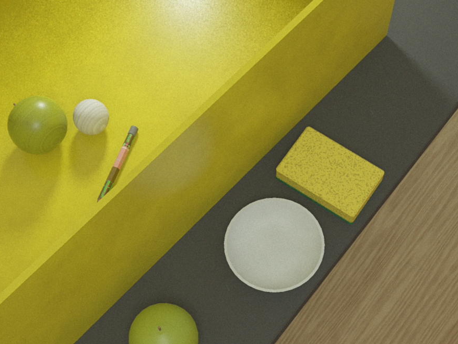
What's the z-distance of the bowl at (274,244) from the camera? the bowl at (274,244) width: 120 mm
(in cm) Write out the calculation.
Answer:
Actual span ≈ 12.0 cm, as given
Edges: (224, 245), (324, 245)
Apparent span = 324 - 224 = 100 px
Focal length ≈ 850 px
Distance = focal length × actual span / apparent span = 850 × 12.0 / 100 = 102.0 cm
